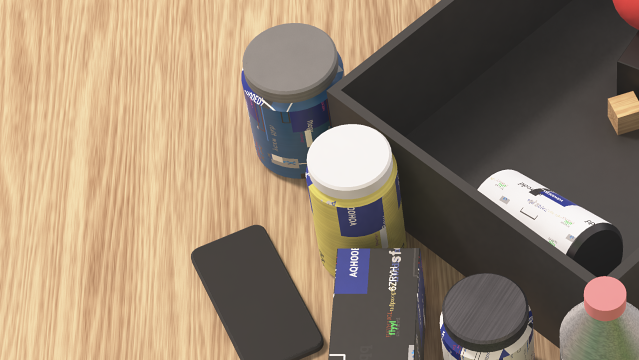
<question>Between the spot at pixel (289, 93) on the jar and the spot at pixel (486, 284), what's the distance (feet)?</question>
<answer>Around 0.8 ft.</answer>
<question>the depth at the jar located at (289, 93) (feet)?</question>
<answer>Around 5.5 ft.</answer>
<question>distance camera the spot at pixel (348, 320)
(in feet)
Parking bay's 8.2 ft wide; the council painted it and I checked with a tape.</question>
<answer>Around 5.2 ft.</answer>
